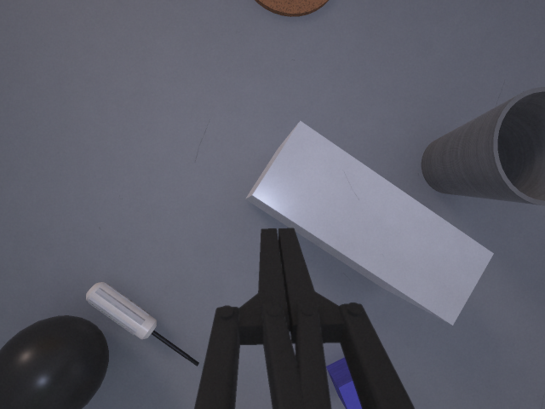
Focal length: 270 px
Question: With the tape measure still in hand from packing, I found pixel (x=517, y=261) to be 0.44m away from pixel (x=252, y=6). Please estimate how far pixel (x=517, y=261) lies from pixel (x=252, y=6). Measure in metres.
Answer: It comes to 0.44m.

